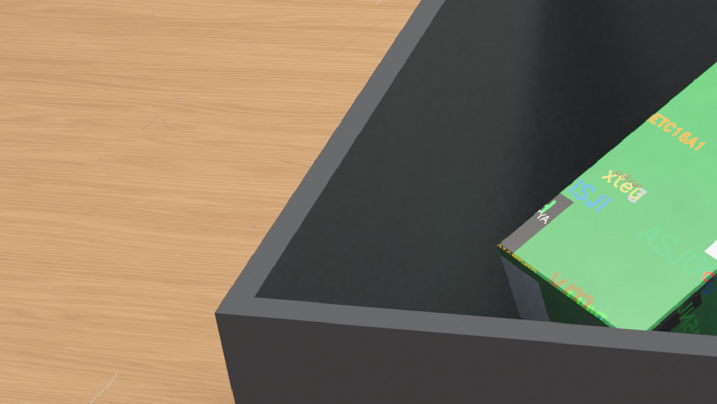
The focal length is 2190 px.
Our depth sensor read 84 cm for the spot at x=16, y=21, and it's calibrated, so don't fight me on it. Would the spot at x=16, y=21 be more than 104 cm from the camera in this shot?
no
